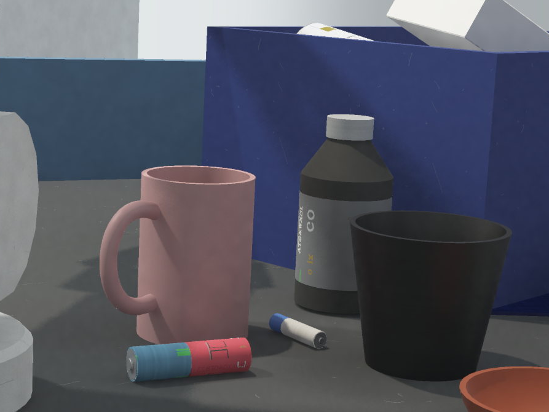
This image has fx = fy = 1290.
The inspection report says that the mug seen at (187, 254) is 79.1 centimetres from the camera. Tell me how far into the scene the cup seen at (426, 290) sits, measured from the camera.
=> 74.2 centimetres
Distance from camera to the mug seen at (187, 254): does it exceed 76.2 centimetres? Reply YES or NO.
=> YES
